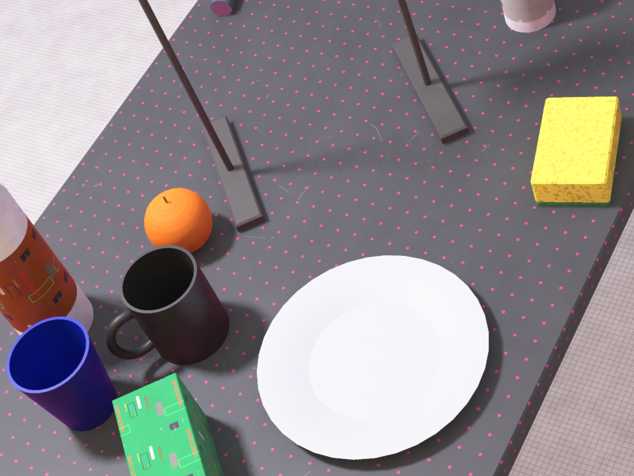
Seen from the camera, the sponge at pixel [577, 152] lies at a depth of 122.6 cm.
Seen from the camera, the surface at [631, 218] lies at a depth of 232.2 cm.
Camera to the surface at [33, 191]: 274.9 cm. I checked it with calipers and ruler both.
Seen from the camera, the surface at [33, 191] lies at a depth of 274.9 cm.
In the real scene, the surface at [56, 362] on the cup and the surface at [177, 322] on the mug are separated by 13.2 cm, point to point.
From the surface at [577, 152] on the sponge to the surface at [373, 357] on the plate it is 26.7 cm.
